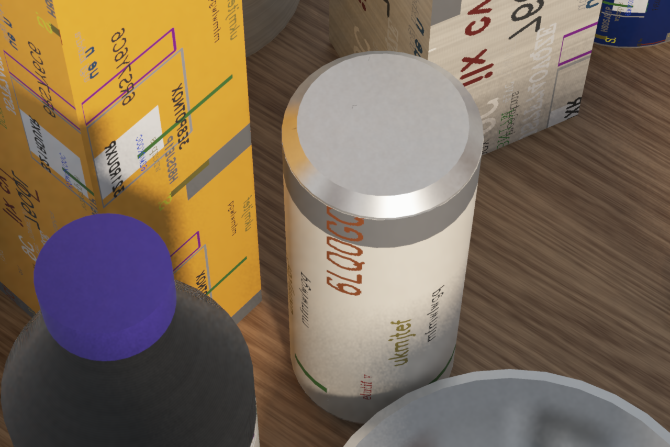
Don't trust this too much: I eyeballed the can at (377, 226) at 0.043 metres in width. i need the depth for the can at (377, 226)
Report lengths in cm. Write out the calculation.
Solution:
Physical span ~ 5.2 cm
Edges: (285, 240), (470, 233)
Span in the image = sqrt((470 - 285)**2 + (240 - 233)**2) = 185 px
Focal length ~ 1760 px
Distance = focal length * physical span / span in the image = 1760 * 5.2 / 185 = 49.5 cm
